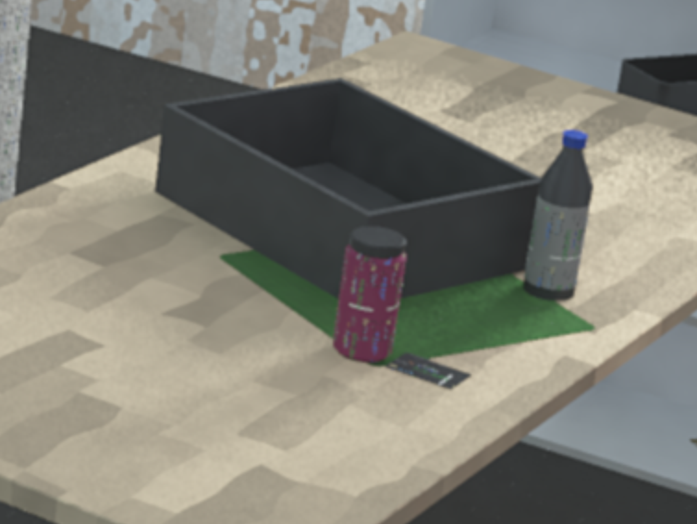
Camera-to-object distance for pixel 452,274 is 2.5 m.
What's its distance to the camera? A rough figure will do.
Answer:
2.5 m.
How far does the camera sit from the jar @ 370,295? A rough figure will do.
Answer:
2.3 m.
